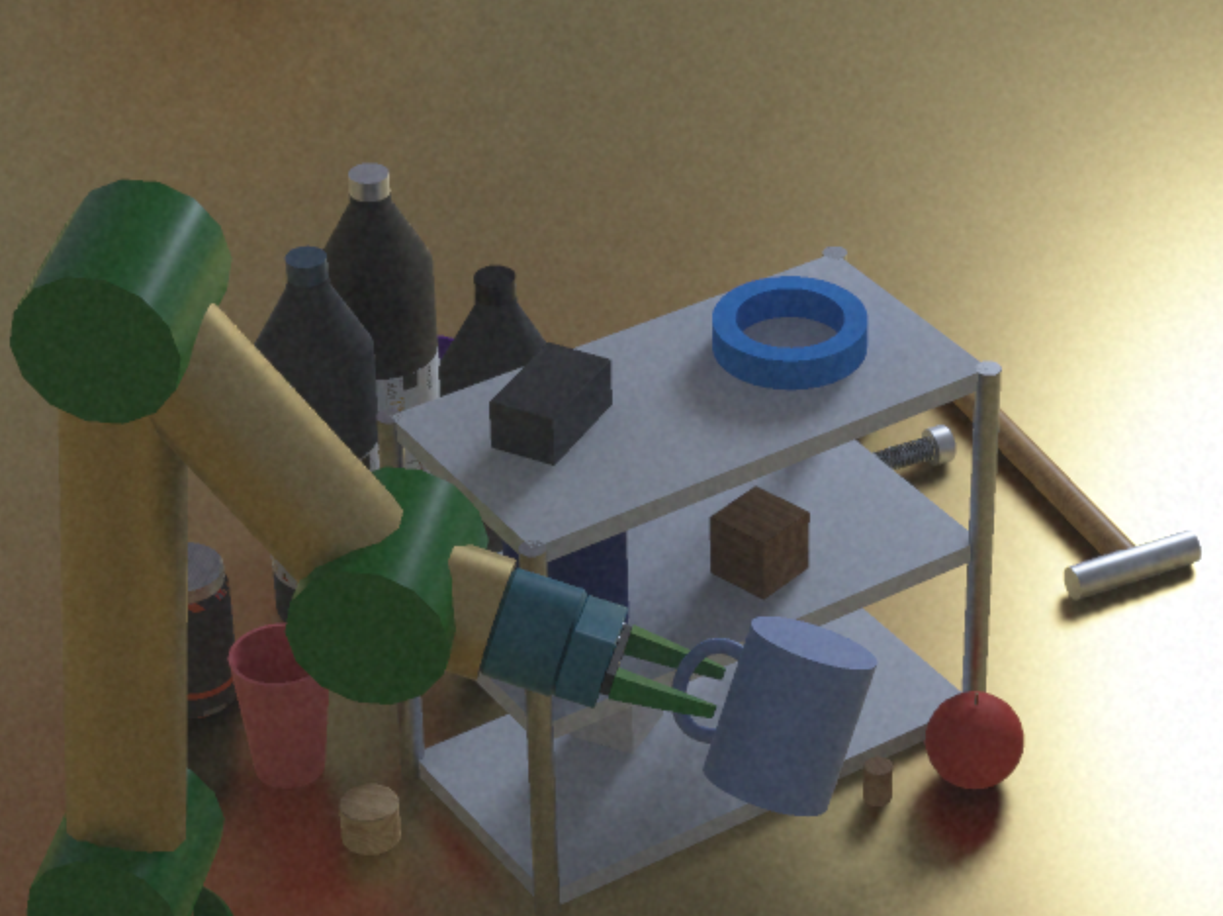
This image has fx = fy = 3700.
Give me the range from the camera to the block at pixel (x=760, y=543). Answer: 256cm
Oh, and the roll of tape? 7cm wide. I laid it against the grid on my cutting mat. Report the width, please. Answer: 7cm
